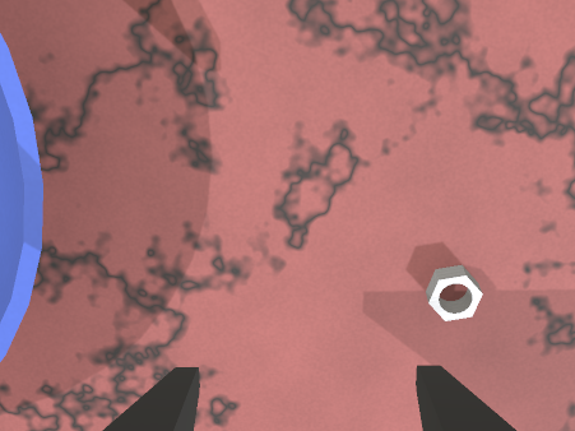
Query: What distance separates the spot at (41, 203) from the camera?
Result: Depth: 0.123 metres.
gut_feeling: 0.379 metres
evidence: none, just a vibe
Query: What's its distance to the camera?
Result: 0.123 metres from the camera.
